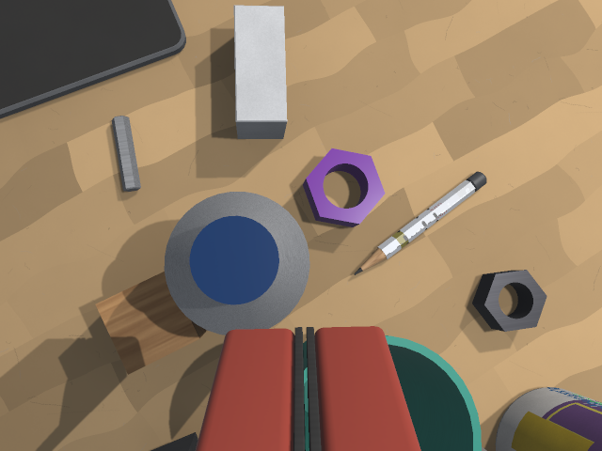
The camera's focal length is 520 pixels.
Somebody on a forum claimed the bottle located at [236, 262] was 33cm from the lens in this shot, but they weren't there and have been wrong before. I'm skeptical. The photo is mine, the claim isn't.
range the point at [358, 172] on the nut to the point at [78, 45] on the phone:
17.2cm
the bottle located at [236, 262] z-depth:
17.5cm
